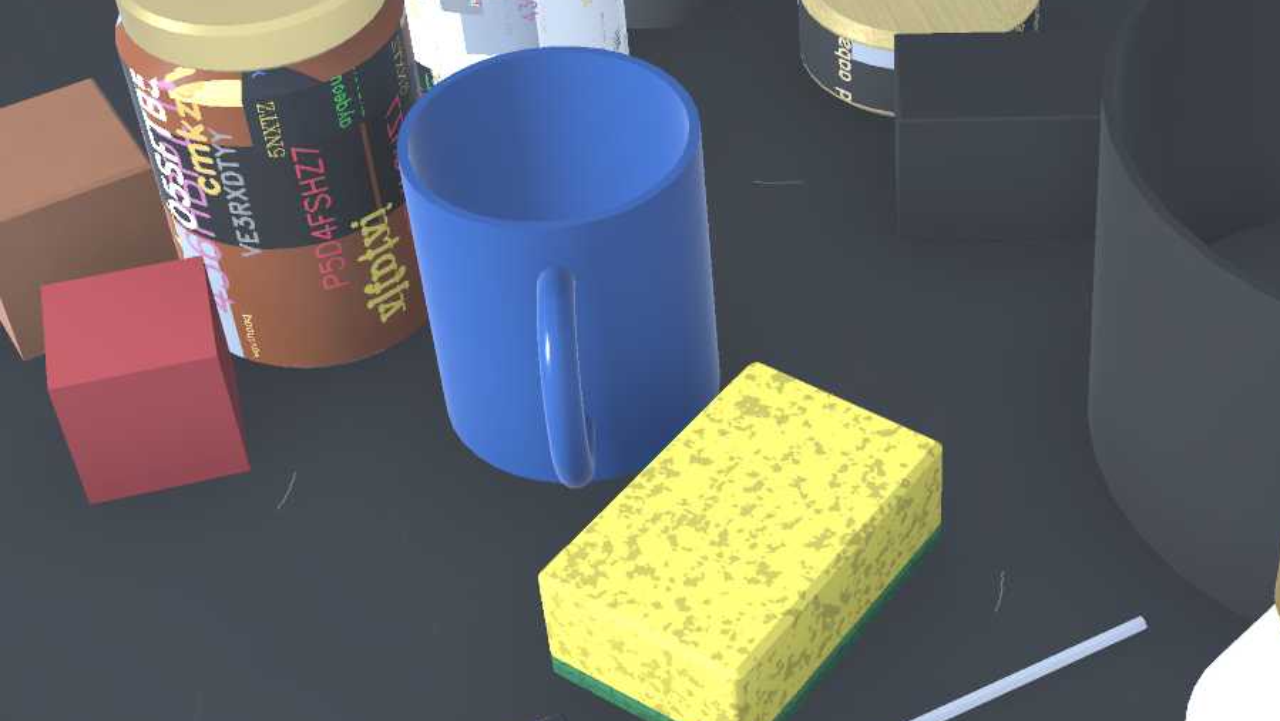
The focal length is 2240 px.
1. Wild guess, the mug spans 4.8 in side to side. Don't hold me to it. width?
approximately 3.1 in
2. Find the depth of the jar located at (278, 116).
approximately 24 in
